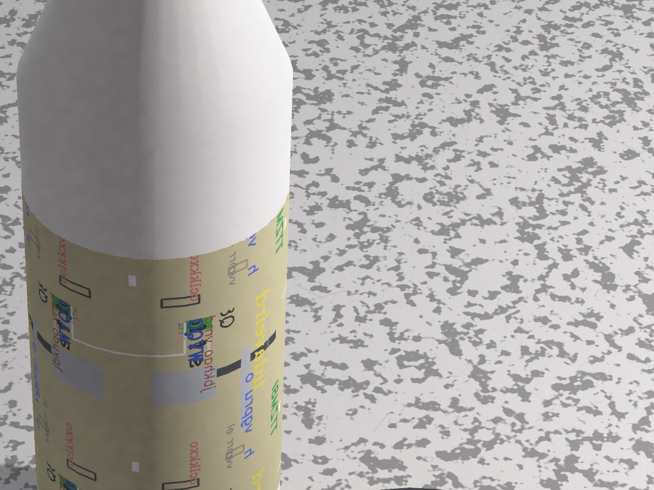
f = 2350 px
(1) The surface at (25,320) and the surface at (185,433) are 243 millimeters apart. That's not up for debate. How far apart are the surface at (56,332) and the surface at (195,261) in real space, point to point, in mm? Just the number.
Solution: 67
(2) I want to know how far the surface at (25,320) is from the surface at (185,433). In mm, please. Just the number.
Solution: 243
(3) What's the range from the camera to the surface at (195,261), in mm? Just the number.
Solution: 804
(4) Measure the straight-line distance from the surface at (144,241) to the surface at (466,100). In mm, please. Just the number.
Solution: 467
